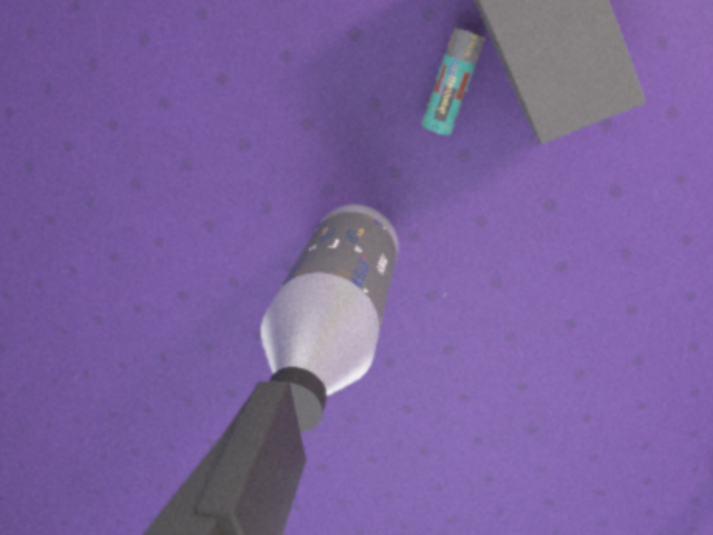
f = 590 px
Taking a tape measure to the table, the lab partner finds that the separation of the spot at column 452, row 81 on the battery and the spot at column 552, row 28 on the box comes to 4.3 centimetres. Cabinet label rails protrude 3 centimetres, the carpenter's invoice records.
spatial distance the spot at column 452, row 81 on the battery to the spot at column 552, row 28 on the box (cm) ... 4.3
